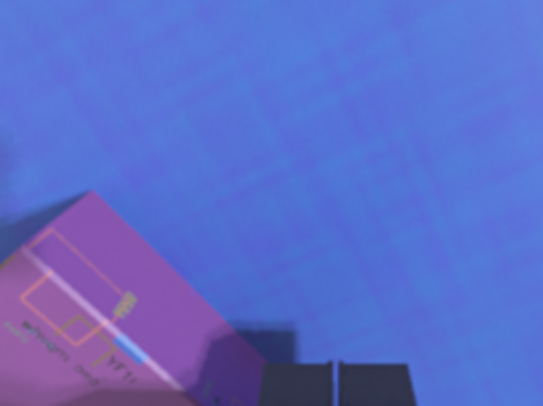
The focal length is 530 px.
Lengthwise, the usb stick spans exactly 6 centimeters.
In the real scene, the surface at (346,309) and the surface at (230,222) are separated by 3 centimeters, point to point.
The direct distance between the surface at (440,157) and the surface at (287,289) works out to 5 centimeters.
